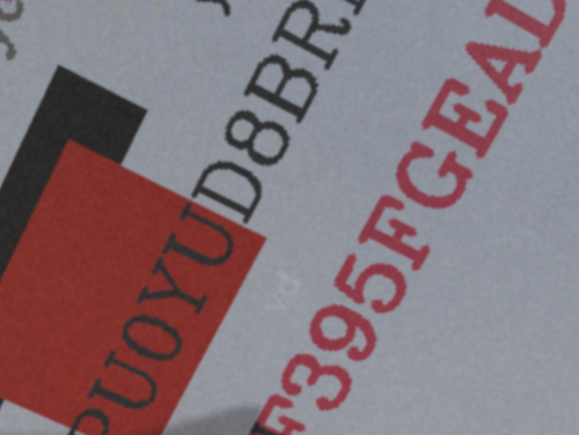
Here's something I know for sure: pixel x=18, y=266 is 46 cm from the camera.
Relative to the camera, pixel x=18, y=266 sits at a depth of 46 cm.
